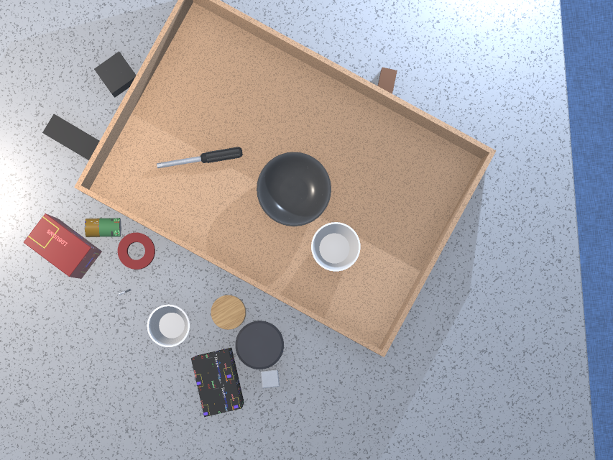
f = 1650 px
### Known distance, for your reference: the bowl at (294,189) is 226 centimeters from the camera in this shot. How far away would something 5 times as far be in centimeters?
1130 centimeters

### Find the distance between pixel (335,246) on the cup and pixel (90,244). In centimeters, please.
About 33 centimeters

